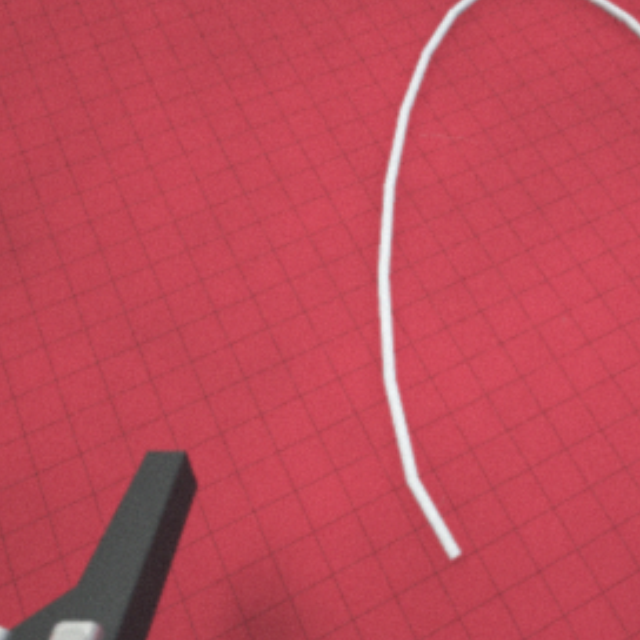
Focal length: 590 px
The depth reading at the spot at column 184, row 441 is 7.1 inches.
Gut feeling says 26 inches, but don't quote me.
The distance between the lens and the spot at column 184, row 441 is 7.1 inches.
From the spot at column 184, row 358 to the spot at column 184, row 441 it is 1 inch.
